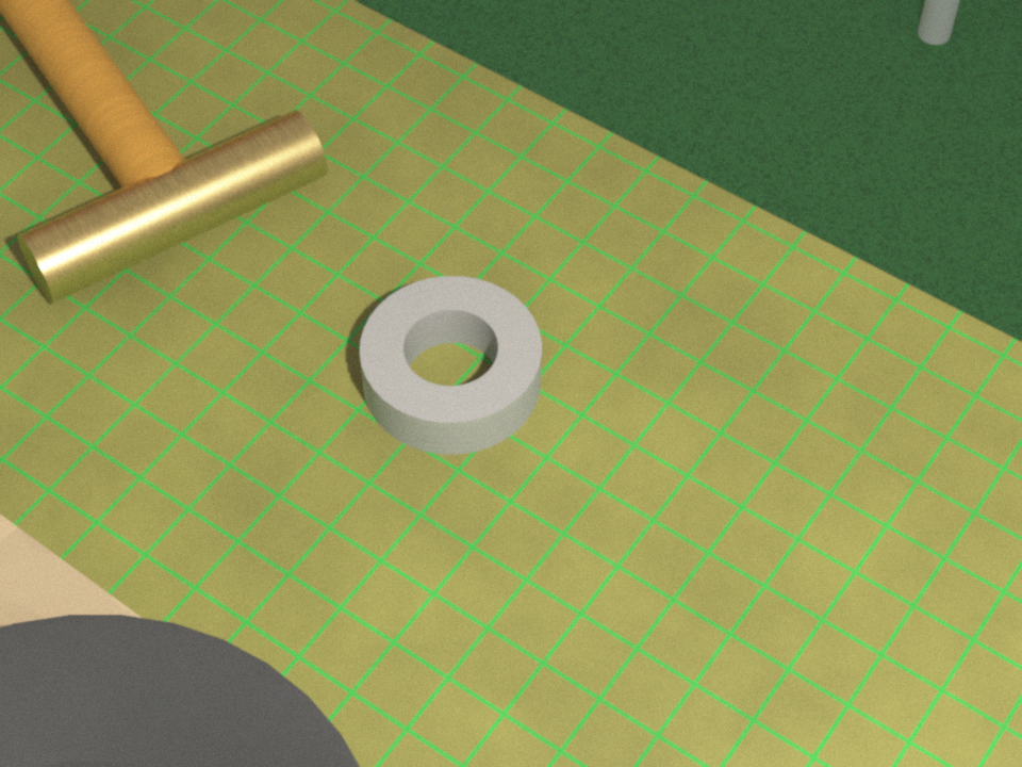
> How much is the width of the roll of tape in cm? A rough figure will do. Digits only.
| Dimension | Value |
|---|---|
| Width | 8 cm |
8
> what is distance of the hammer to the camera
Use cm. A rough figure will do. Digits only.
89
